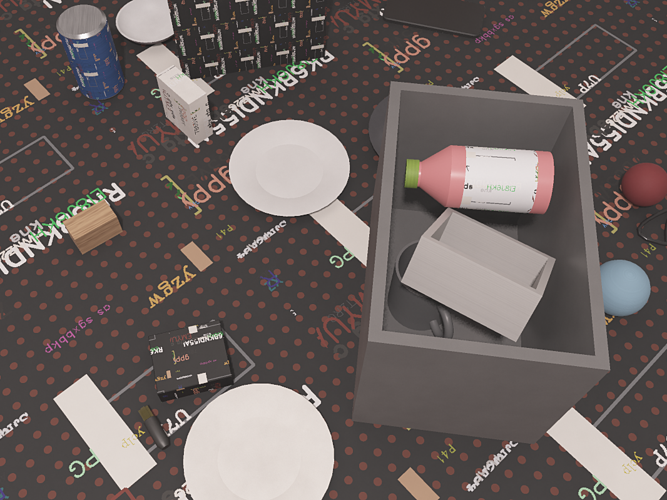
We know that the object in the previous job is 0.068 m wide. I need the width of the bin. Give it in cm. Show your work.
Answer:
Depth ≈ 64.1 cm
Opposite edges: (419, 242), (538, 302)
Span in pixels = √((538 - 419)² + (302 - 242)²) = 133 px
Focal length ≈ 700 px
True span = depth · span in pixels / focal length = 64.1 · 133 / 700 = 12.2 cm
